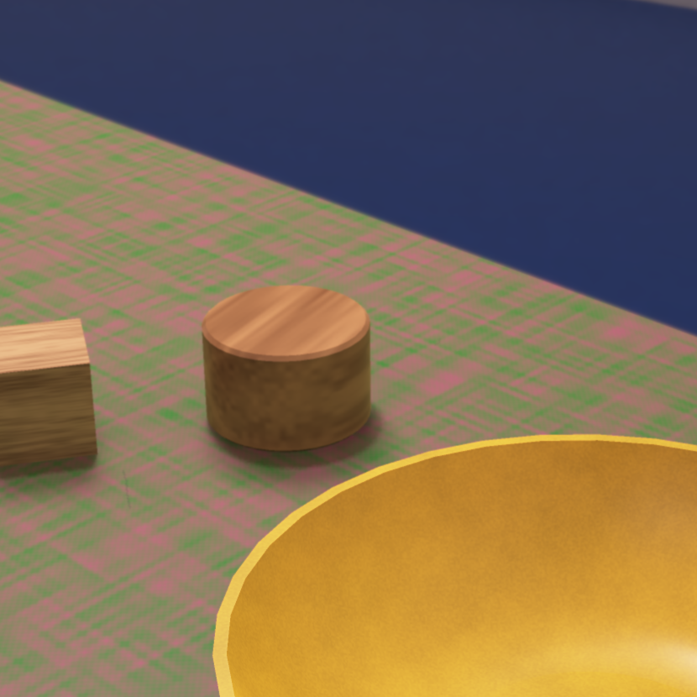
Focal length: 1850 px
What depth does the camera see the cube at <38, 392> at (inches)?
Estimated at 22 in.

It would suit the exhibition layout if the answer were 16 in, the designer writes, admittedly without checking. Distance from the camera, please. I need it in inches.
Maybe 22 in.

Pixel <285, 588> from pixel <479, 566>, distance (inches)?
They're about 2 in apart.

